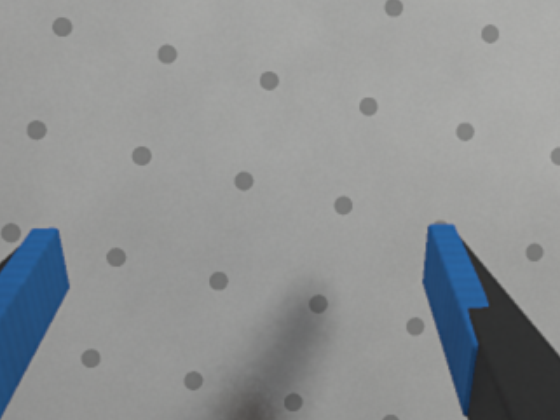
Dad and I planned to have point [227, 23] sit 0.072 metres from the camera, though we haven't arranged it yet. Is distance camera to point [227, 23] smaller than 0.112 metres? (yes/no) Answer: No
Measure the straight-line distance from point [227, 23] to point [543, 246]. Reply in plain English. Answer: Roughly 0.1 metres.
